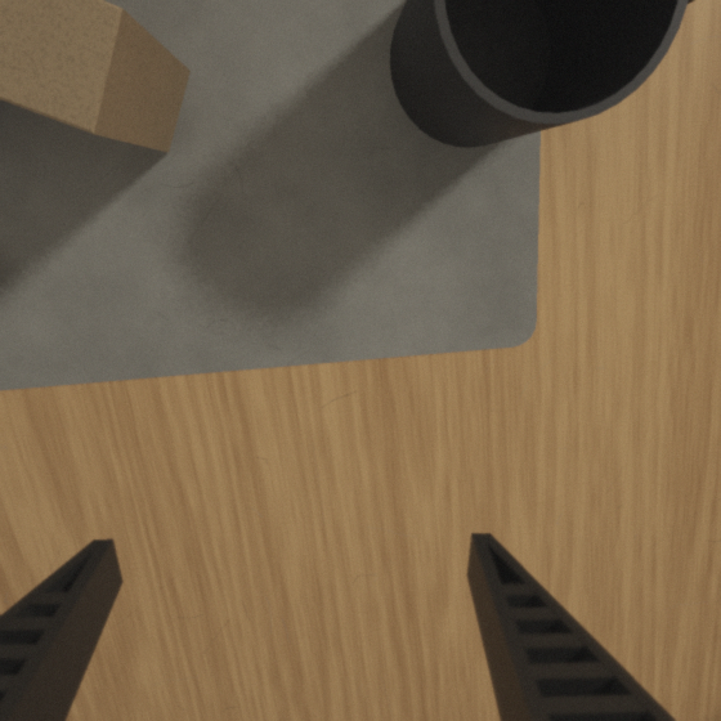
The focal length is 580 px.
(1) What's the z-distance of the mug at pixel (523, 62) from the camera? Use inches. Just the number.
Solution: 10.2
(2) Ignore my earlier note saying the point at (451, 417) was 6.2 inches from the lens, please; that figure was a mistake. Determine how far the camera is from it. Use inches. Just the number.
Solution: 12.2
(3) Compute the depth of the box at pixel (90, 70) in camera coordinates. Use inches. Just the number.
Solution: 6.6
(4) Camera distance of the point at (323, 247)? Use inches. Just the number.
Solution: 11
